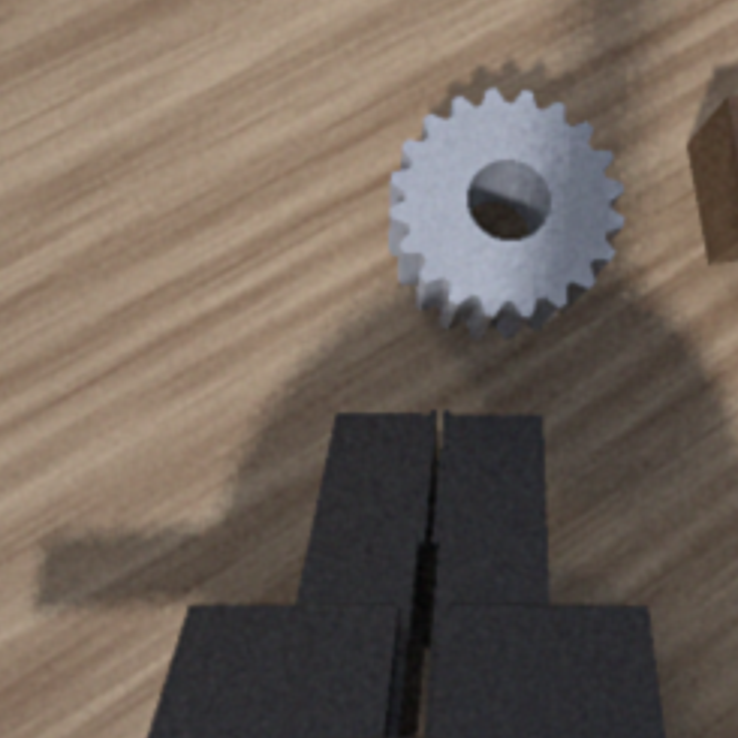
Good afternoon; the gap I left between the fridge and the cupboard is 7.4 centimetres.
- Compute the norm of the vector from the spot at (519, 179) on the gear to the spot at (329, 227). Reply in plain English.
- The direct distance between the spot at (519, 179) on the gear and the spot at (329, 227) works out to 3.4 centimetres.
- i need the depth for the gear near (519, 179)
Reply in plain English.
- The depth of the gear near (519, 179) is 15.7 centimetres.
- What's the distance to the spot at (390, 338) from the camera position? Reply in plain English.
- The spot at (390, 338) has a depth from the camera of 17 centimetres.
